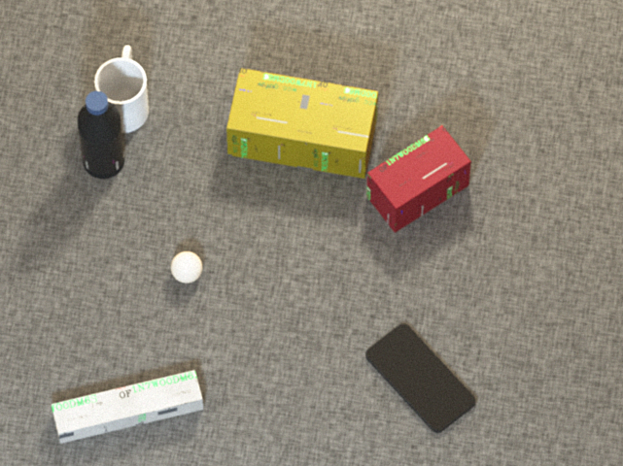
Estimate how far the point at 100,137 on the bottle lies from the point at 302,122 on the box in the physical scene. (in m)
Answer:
about 0.28 meters
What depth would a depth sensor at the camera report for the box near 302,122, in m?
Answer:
about 5.1 meters
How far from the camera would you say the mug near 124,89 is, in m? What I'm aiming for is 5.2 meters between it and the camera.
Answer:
about 5.21 meters
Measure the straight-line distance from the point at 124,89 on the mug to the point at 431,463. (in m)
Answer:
about 0.7 meters
